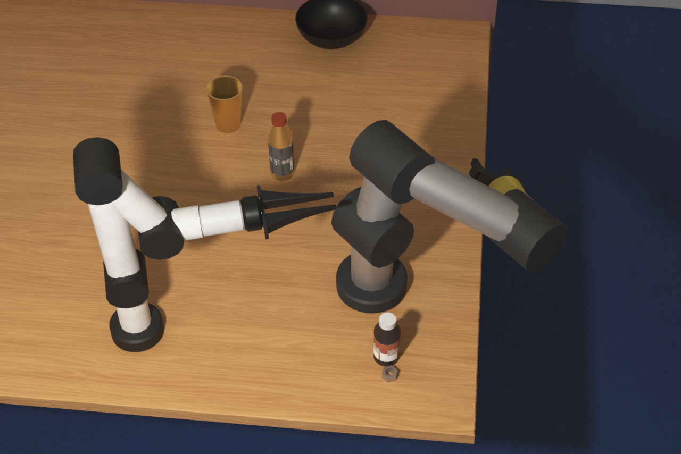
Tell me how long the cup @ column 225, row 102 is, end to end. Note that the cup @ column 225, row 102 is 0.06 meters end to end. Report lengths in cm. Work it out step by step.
True size ≈ 6.0 cm (as stated)
Answer: 6.0 cm
